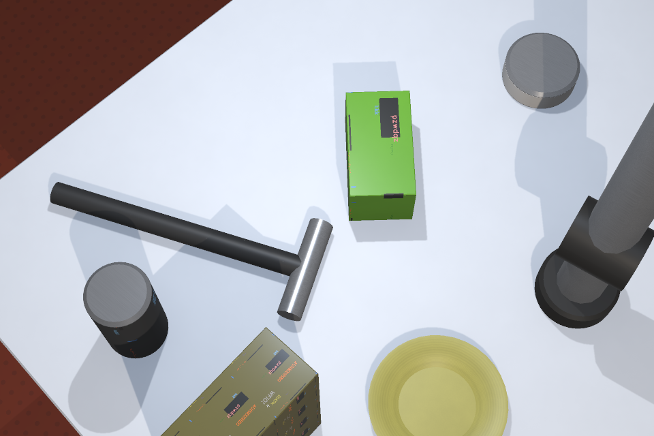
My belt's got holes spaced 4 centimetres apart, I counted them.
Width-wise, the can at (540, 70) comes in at 8.3 centimetres.
